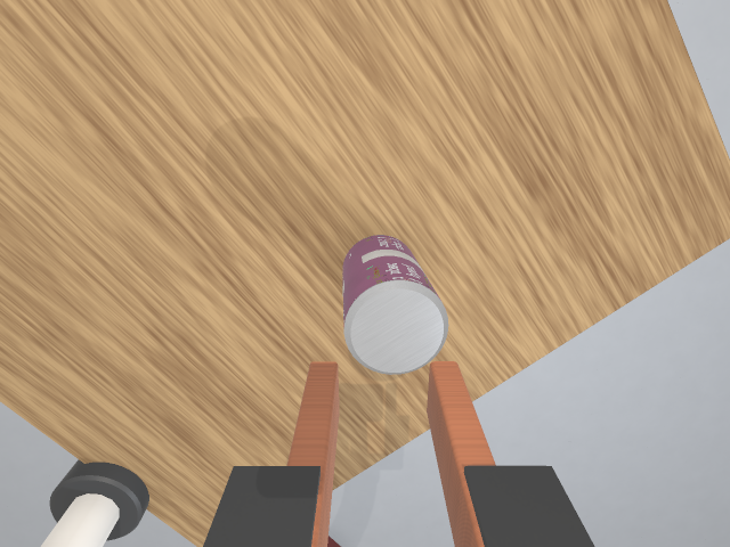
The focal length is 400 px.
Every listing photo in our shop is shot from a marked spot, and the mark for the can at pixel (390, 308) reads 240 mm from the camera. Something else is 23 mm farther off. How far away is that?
263 mm
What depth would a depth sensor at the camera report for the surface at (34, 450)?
Approx. 1181 mm
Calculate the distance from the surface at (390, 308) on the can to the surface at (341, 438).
Approx. 241 mm
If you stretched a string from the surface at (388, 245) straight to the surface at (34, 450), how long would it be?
Approx. 1432 mm
